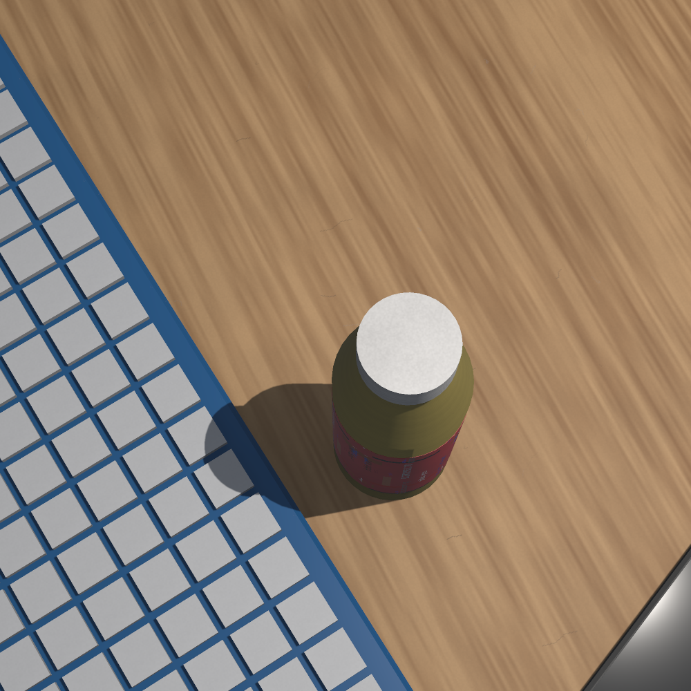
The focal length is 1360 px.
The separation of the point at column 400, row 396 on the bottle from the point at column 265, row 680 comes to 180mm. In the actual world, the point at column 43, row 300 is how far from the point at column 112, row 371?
Approximately 48mm
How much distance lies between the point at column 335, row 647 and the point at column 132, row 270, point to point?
Approximately 201mm
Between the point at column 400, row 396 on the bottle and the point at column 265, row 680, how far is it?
180mm
